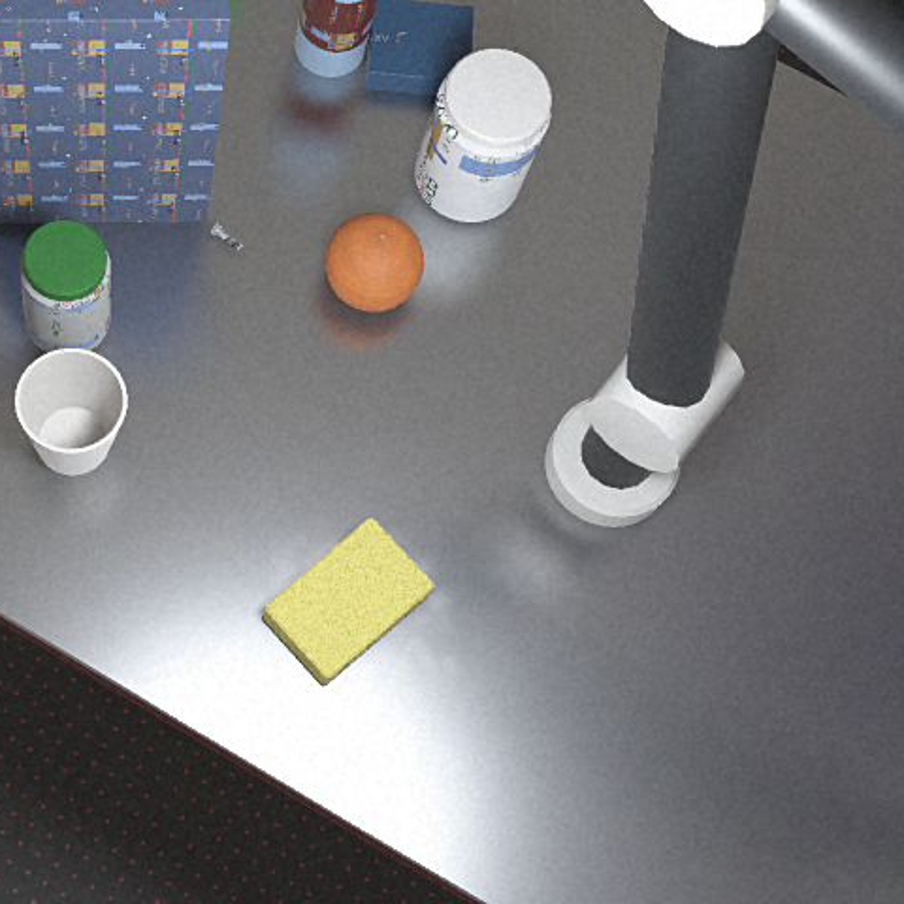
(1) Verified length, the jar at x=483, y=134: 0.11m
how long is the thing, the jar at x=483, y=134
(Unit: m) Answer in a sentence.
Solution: It's 0.11m, as stated.
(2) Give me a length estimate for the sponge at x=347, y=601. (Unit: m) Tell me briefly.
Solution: 0.08m end to end.
